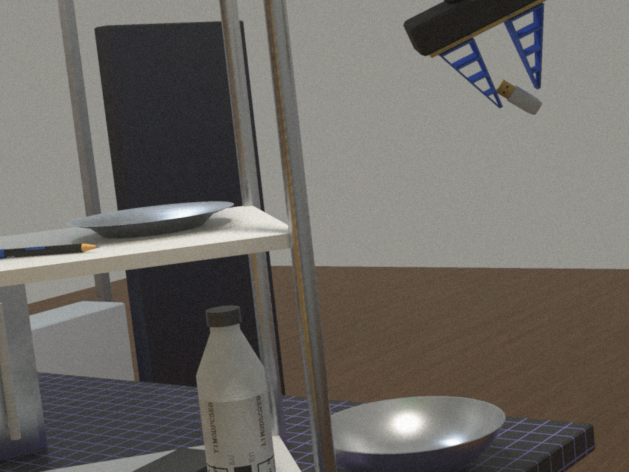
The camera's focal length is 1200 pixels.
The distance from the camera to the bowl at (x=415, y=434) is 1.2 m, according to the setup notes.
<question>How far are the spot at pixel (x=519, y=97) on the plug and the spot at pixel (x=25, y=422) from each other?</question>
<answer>0.68 m.</answer>
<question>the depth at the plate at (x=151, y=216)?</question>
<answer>1.145 m.</answer>
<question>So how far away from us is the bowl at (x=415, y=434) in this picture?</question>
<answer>1.2 m.</answer>
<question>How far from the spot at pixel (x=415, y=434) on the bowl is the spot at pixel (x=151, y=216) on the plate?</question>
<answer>0.341 m.</answer>
